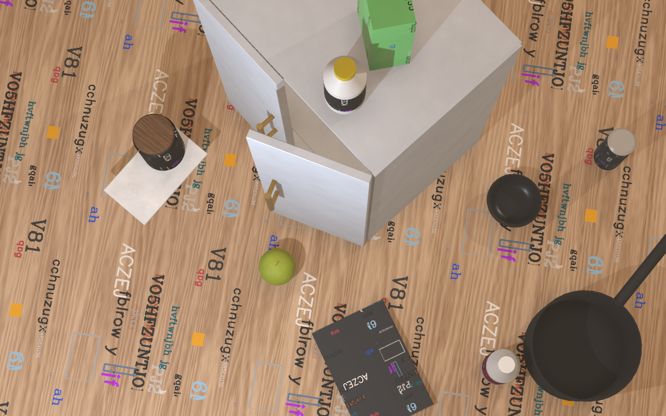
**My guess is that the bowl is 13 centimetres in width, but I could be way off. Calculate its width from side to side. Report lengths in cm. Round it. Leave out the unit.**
11

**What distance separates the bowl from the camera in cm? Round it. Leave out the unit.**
232

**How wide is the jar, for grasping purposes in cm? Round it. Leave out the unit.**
8

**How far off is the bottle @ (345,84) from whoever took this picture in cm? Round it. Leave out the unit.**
164

